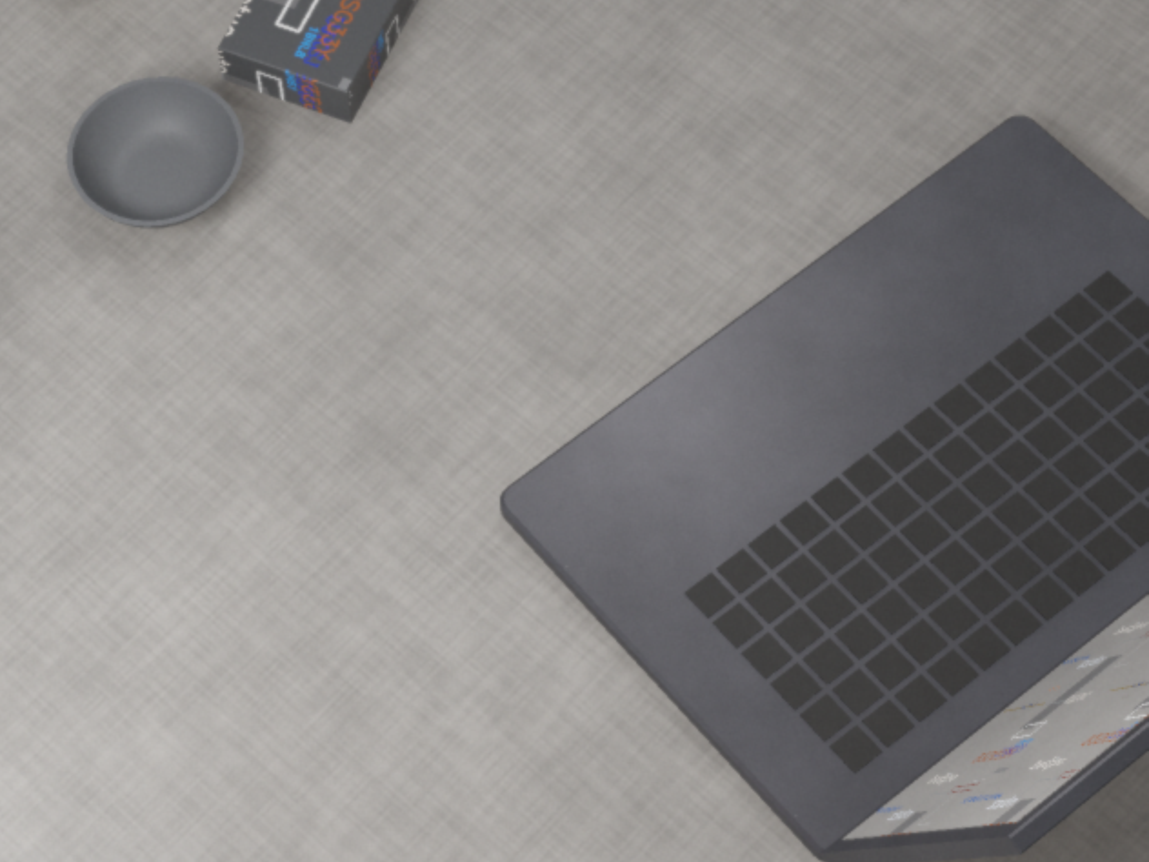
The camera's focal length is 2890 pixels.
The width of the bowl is 0.09 meters.
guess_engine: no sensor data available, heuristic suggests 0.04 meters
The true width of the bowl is 0.09 meters.
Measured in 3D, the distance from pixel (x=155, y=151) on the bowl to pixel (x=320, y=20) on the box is 0.11 meters.
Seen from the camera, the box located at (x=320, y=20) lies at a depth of 1.47 meters.
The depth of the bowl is 1.47 meters.
